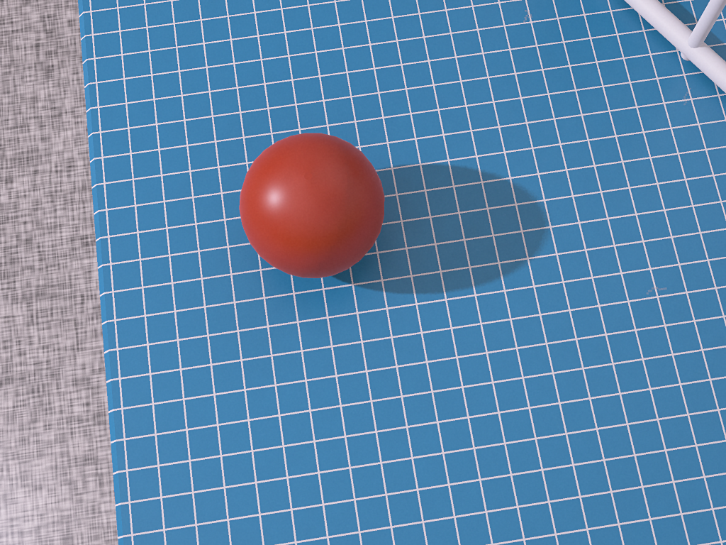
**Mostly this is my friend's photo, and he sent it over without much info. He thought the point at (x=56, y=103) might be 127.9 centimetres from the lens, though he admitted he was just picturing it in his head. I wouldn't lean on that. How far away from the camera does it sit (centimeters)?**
128.7 centimetres

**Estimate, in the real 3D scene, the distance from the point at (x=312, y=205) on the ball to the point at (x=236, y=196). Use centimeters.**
5.3 centimetres

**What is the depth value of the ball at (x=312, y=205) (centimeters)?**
27.2 centimetres

